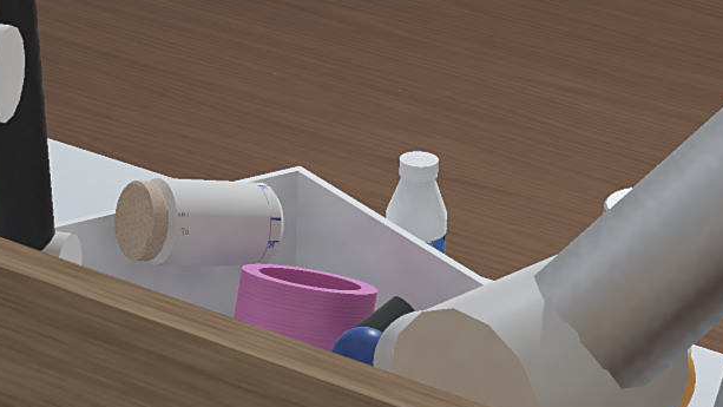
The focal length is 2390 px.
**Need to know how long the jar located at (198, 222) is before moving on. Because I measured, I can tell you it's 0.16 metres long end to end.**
0.16 metres

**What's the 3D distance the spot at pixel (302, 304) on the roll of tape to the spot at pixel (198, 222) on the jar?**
0.17 metres

